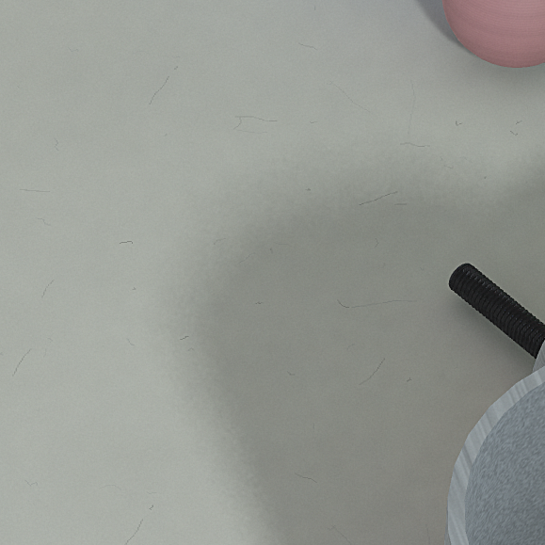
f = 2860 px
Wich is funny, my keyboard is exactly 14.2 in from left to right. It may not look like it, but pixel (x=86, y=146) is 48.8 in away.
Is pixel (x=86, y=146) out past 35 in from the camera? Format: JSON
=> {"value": true}
